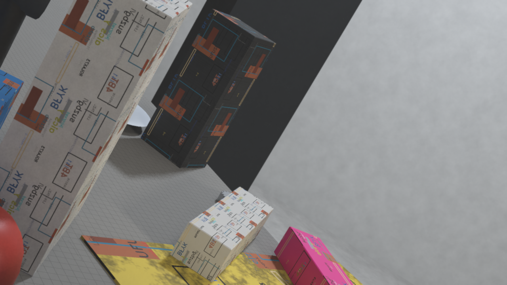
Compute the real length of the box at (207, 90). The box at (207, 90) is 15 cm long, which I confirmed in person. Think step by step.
Physical span = 15.0 cm (given)
So the length is 15.0 cm.
